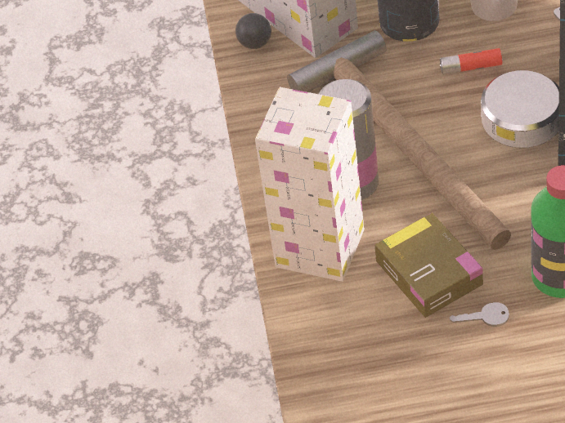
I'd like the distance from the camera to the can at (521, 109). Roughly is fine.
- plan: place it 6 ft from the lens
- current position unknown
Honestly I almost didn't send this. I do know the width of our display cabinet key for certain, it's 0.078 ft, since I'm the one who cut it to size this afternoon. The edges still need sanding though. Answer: 7 ft.
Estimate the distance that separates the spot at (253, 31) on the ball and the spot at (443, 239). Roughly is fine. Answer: 1 ft.
